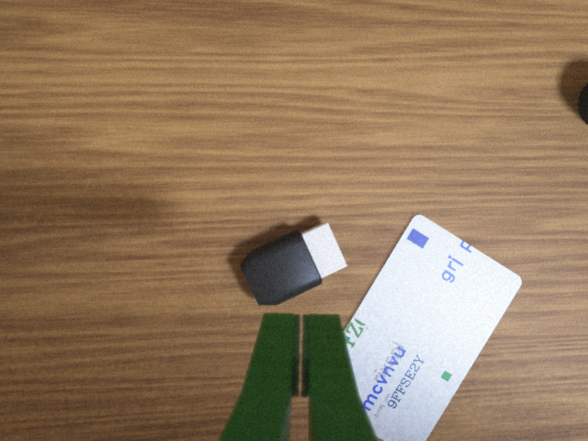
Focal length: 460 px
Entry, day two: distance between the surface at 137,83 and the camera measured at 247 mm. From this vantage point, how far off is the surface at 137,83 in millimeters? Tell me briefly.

The depth is 247 mm.

